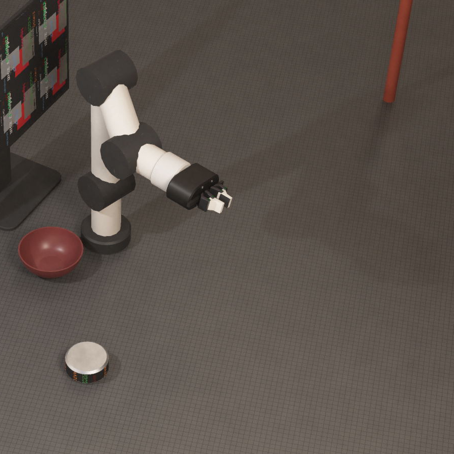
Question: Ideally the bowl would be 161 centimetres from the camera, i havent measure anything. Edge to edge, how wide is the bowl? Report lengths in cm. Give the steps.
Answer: Depth ≈ 306.1 cm
Opposite edges: (18, 252), (82, 252)
Size in pixels = 82 - 18 = 64 px
Focal length ≈ 1470 px
Real size = depth * size in pixels / focal length = 306.1 * 64 / 1470 = 13.3 cm
